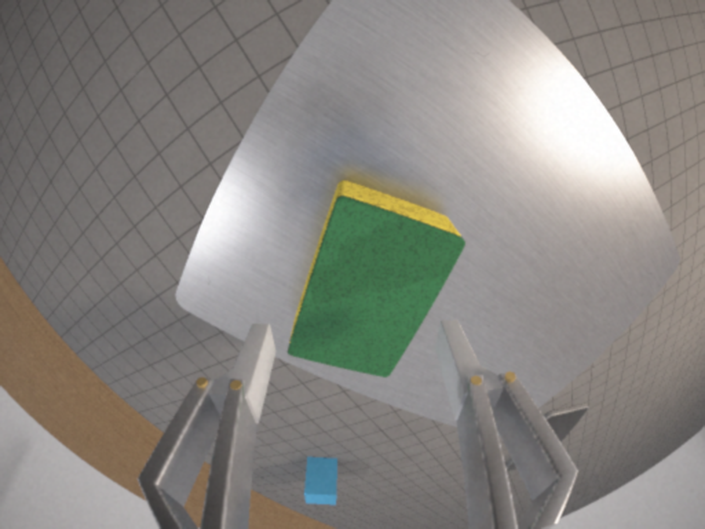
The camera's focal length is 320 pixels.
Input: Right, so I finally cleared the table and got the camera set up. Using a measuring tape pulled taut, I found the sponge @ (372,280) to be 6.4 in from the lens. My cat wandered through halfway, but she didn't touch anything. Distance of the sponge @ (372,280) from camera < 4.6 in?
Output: No.
